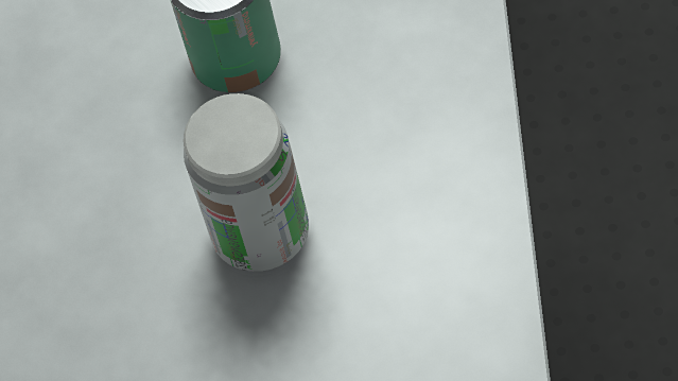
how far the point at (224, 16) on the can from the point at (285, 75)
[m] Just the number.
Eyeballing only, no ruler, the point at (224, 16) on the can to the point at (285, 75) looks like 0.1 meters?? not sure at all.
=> 0.11
